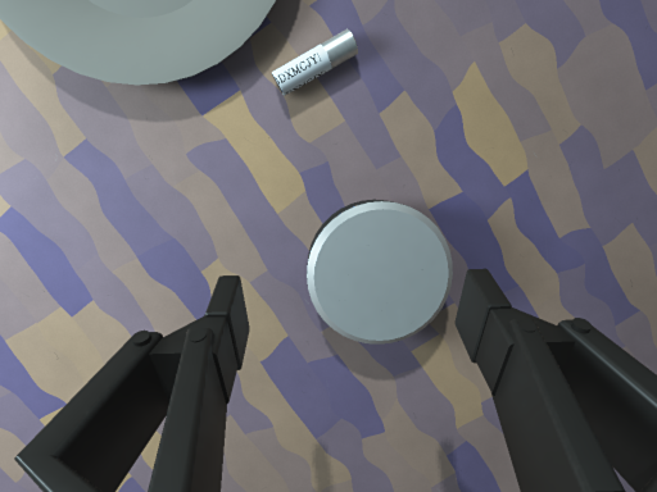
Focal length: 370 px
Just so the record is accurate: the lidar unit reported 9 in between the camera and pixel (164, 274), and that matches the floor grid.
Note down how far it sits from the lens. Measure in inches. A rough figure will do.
9 in
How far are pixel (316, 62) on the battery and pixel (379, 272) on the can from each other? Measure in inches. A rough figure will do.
About 5 in
